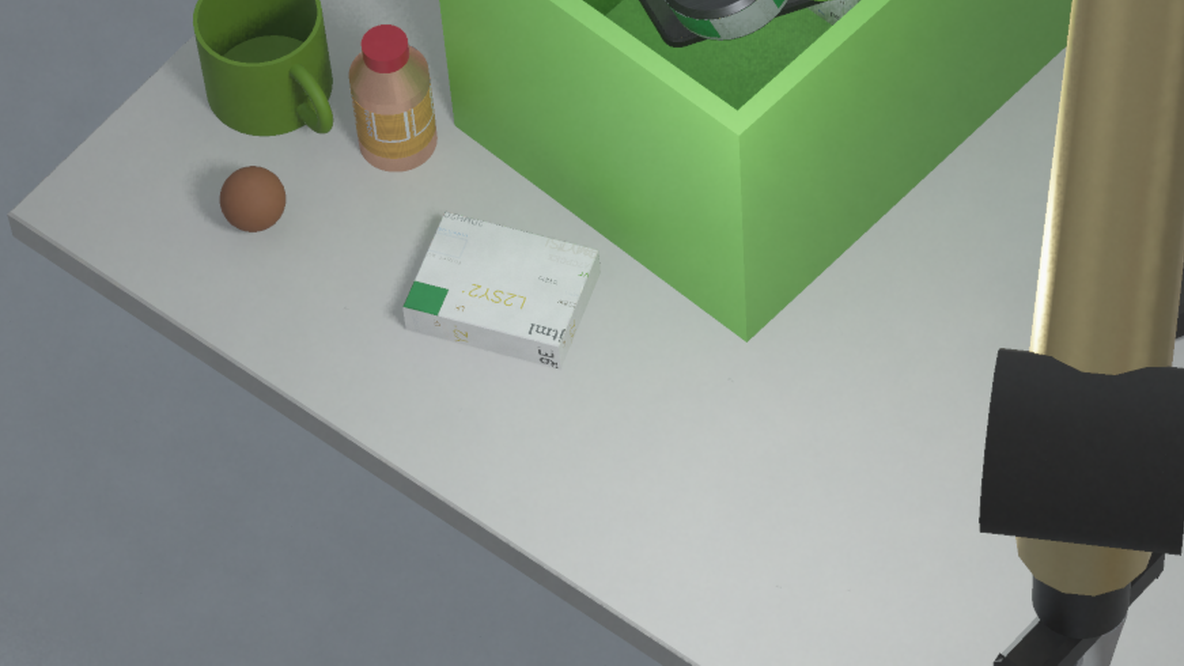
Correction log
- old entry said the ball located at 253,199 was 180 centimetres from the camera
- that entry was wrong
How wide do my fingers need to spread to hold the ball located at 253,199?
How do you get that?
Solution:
Depth: about 287.3 cm
Edges: (220, 199), (284, 199)
Apparent span = 284 - 220 = 64 px
Focal length: about 4480 px
Physical span = depth * apparent span / focal length = 287.3 * 64 / 4480 = 4.1 cm
